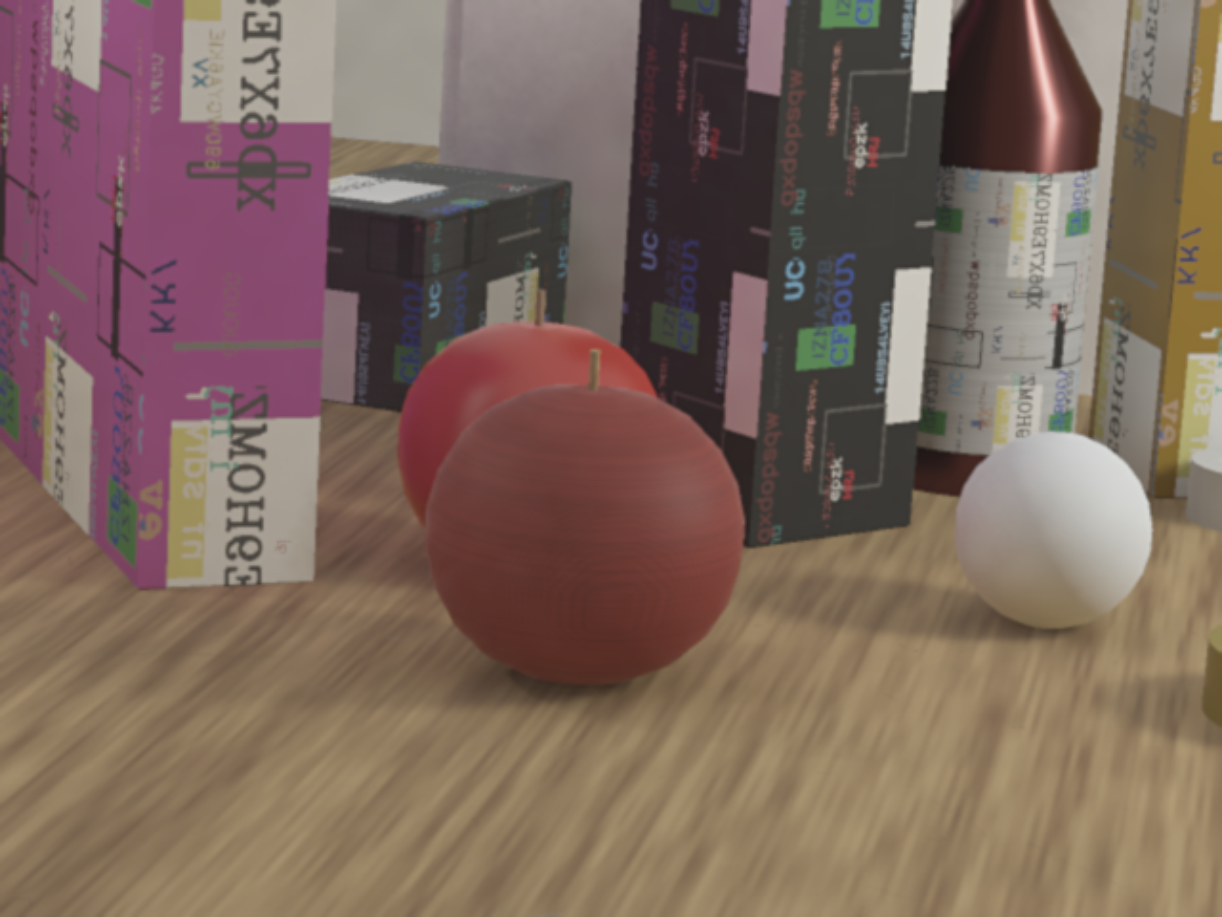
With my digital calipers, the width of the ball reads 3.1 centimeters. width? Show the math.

Actual size = 3.1 cm (given)
No estimate is needed, so the answer is 3.1 cm.
